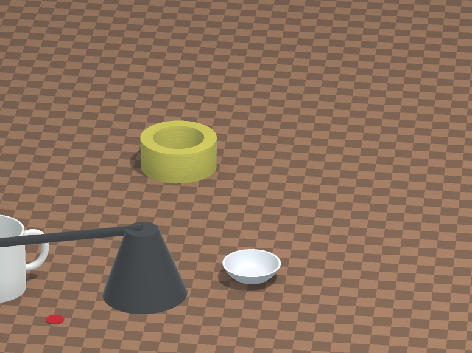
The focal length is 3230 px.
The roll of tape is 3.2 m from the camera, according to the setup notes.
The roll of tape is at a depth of 3.2 m.
